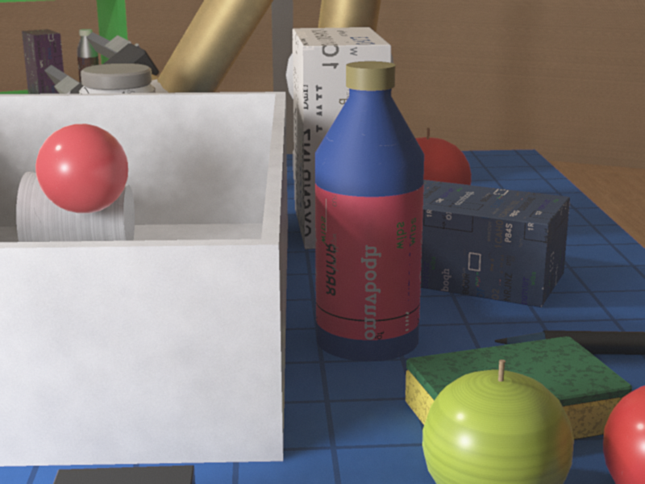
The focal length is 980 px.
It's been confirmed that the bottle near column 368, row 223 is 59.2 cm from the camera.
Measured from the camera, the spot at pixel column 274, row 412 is 50.3 cm away.
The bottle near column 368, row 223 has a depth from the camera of 59.2 cm.
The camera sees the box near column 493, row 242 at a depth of 70.4 cm.
